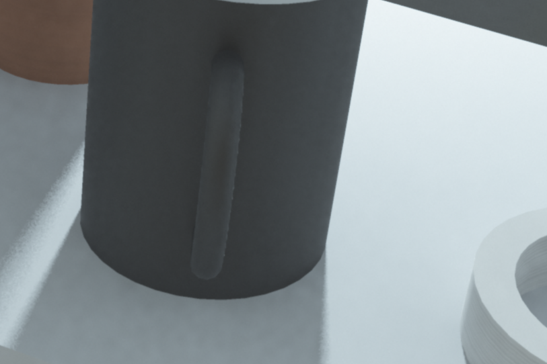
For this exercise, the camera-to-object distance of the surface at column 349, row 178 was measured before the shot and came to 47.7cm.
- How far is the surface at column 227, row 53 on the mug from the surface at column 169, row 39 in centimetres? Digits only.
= 1.6
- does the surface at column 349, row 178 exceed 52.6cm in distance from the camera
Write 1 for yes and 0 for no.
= 0
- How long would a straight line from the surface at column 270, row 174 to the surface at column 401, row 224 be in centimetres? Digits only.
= 7.6
